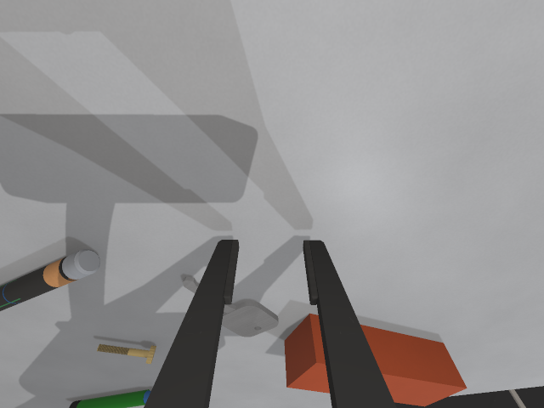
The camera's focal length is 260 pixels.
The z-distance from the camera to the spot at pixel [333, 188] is 0.093 metres.
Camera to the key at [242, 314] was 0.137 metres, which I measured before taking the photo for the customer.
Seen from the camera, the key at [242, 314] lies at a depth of 0.137 metres.
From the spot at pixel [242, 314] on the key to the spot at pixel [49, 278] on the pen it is 0.085 metres.
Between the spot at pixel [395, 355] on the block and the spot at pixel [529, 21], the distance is 0.151 metres.
